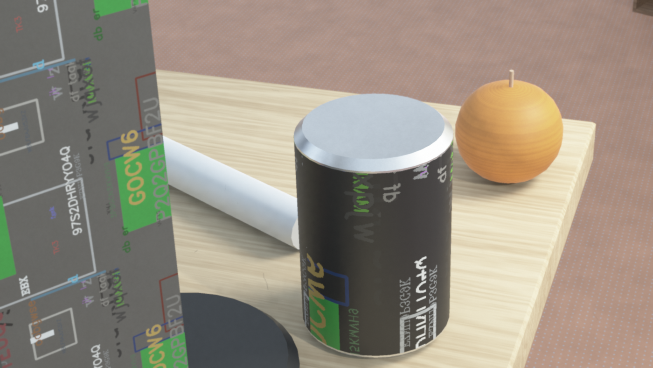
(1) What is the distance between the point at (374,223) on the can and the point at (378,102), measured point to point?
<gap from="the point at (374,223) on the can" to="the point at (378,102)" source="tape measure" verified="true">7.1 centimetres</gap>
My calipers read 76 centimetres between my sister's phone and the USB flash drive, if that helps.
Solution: 7.1 centimetres
